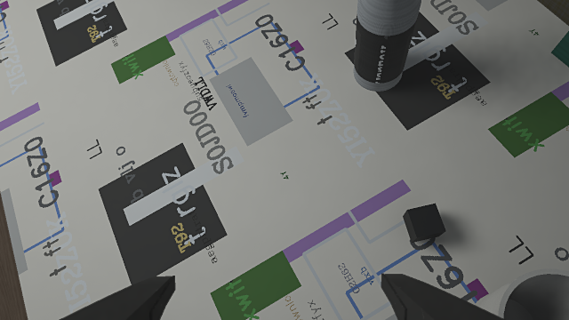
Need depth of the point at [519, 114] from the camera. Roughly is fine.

Approximately 35 centimetres

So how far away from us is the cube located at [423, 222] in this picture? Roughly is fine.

Approximately 30 centimetres

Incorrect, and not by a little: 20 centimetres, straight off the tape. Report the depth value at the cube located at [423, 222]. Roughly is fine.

20 centimetres

